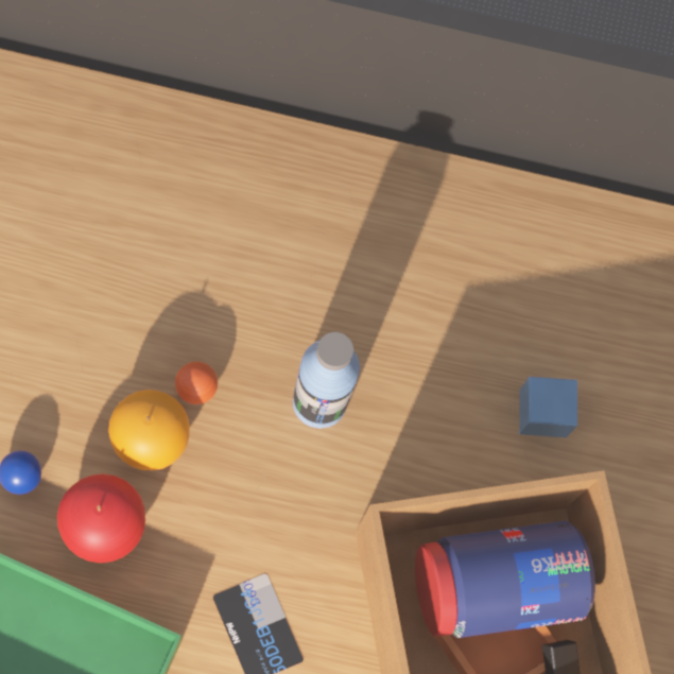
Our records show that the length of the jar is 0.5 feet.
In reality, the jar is 0.3 feet wide.
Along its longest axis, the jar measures 0.5 feet.
